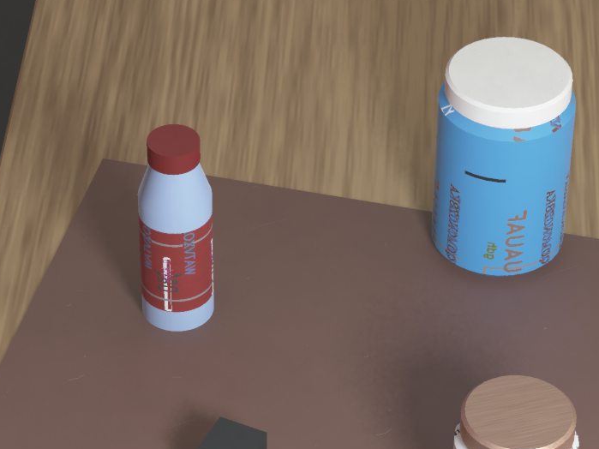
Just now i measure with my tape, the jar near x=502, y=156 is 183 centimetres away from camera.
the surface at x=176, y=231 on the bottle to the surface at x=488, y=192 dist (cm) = 23
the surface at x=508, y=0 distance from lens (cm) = 219
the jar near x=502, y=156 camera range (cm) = 183
